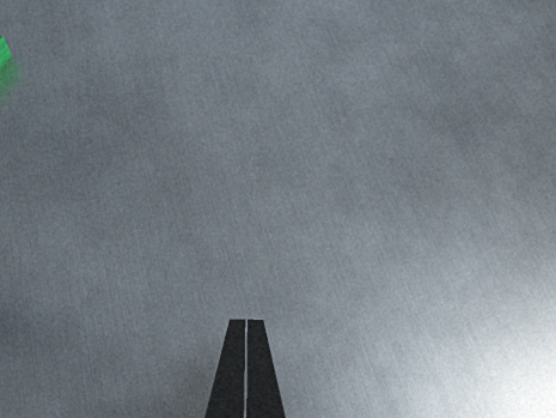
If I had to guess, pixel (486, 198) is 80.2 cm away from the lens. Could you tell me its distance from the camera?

That's 29.8 cm.

